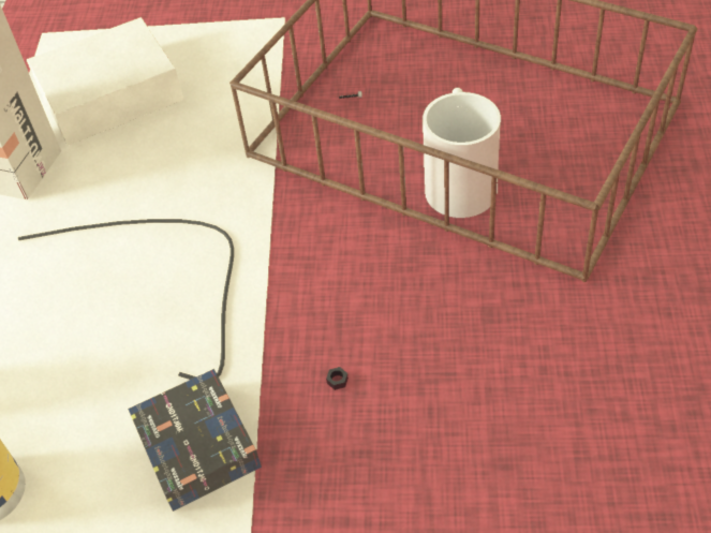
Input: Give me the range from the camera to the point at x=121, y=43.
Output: 106.9 centimetres.
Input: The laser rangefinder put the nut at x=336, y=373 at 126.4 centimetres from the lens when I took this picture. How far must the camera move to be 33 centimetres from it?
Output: 93.4 centimetres.
